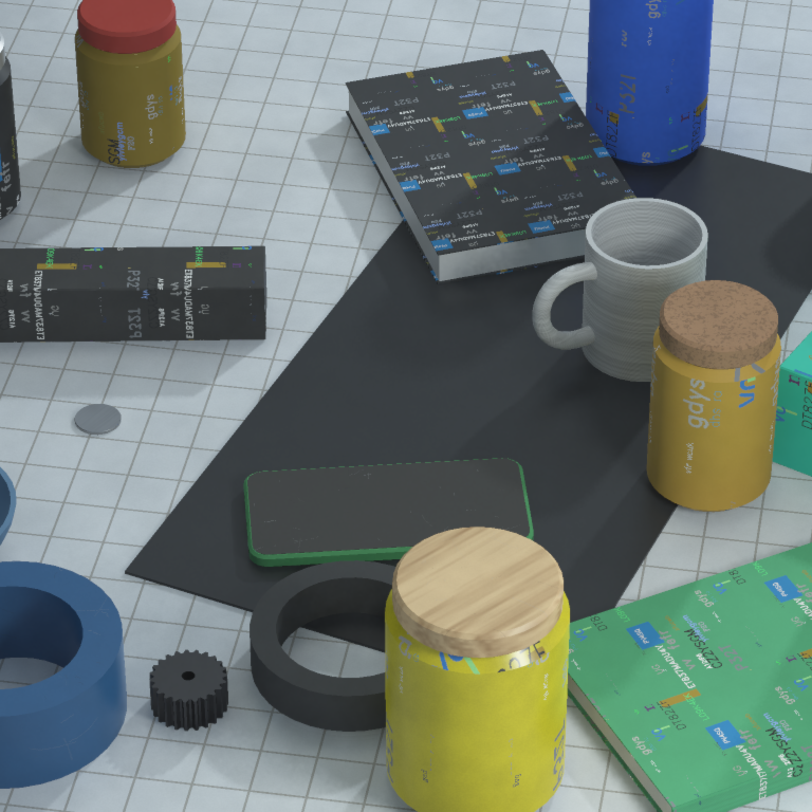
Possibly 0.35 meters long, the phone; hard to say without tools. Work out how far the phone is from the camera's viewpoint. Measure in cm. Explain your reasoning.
Actual span ≈ 15.0 cm
Edges: (246, 520), (527, 503)
Span in the image = √((527 − 246)² + (520 − 503)²) = 282 px
Focal length ≈ 3600 px
Depth = focal length × actual span / span in the image = 3600 × 15.0 / 282 = 191.5 cm
